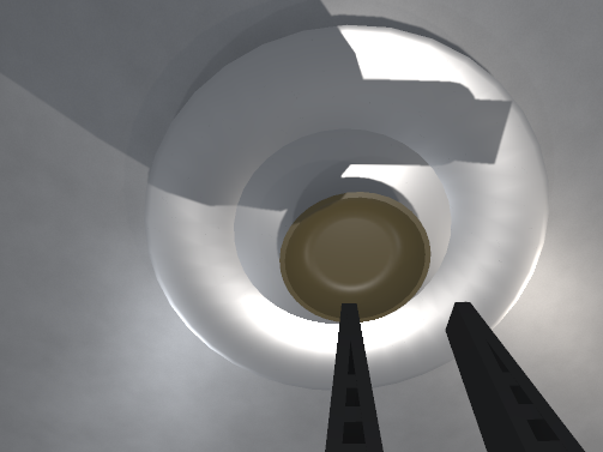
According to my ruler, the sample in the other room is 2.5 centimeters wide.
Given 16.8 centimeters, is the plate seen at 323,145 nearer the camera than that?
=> nope
